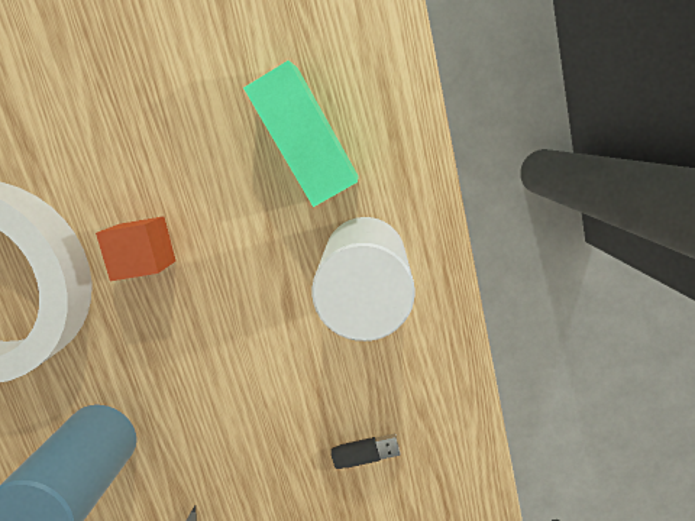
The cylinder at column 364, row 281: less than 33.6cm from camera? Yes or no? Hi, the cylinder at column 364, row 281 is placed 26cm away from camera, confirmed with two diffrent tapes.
Yes

